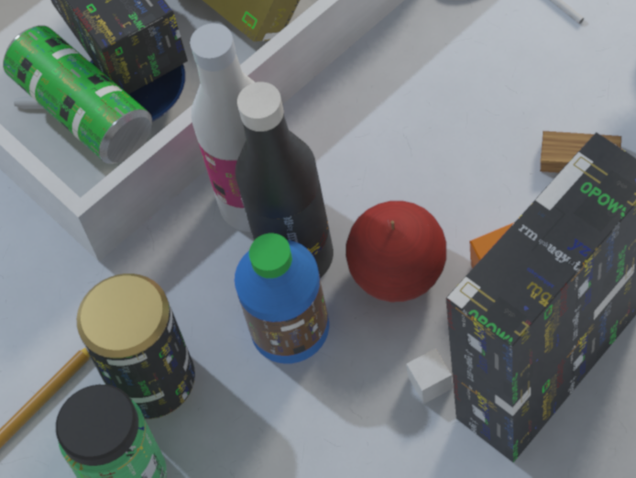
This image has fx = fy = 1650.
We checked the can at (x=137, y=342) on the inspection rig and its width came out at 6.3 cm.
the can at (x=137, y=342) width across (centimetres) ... 6.3
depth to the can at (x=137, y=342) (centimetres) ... 116.5
